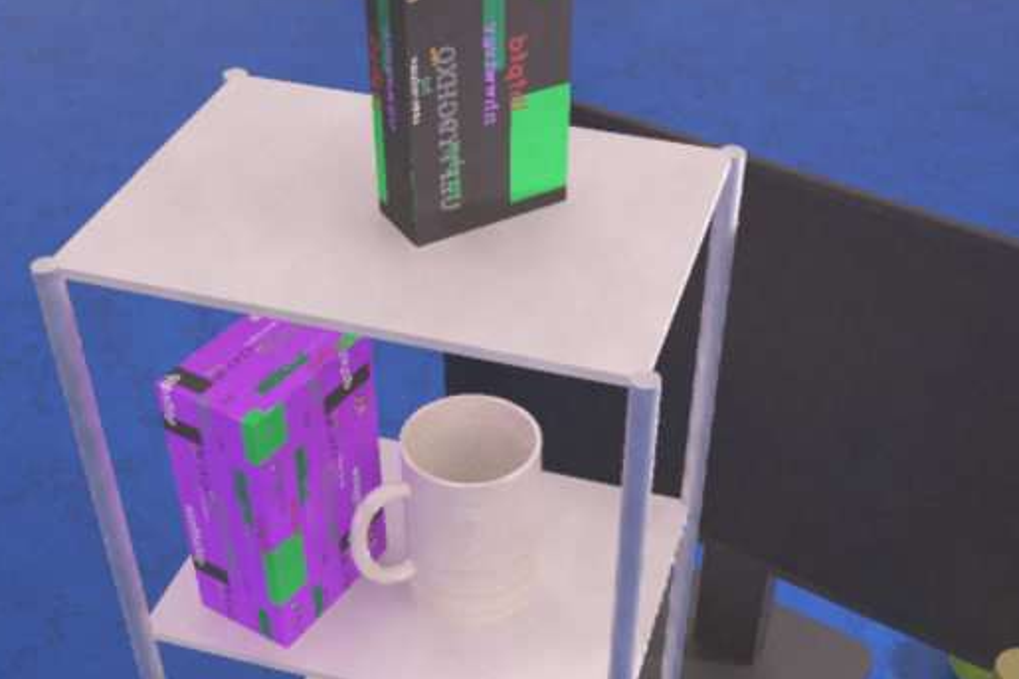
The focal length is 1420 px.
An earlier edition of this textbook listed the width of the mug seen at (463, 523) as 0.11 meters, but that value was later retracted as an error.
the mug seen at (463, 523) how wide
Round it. The width of the mug seen at (463, 523) is 0.1 meters.
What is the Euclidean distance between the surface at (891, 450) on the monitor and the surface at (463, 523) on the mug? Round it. The segment joining the surface at (891, 450) on the monitor and the surface at (463, 523) on the mug has a length of 0.31 meters.
